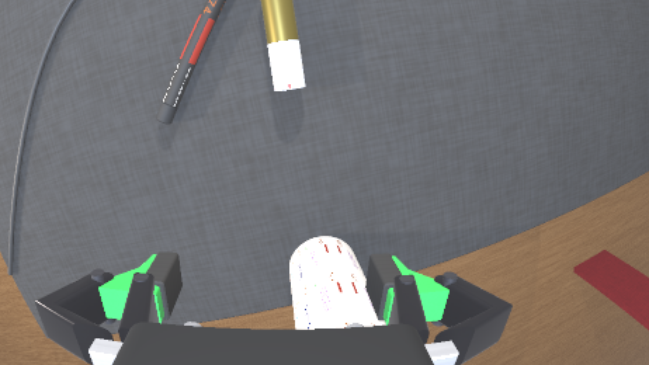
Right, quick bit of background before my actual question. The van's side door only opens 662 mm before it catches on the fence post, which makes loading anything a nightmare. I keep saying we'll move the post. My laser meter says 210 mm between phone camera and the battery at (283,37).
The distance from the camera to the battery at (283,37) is 210 mm.
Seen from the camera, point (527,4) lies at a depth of 248 mm.
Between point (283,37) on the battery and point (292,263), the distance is 159 mm.
